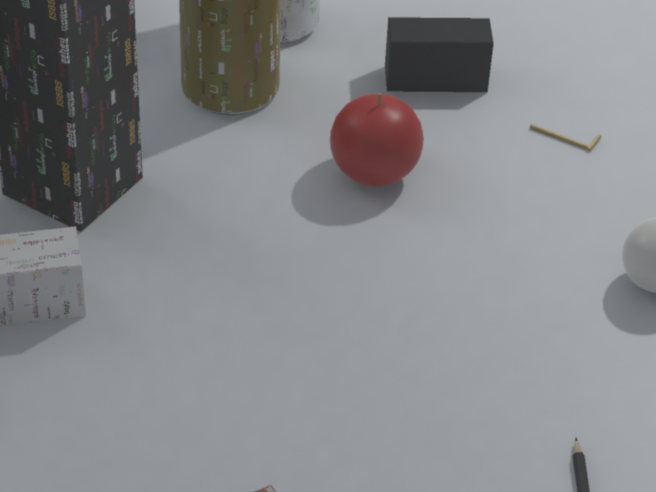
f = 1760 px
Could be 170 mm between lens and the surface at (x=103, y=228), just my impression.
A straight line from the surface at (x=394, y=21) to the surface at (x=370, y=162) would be 155 mm long.
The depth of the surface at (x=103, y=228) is 1207 mm.
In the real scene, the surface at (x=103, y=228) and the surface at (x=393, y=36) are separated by 267 mm, point to point.
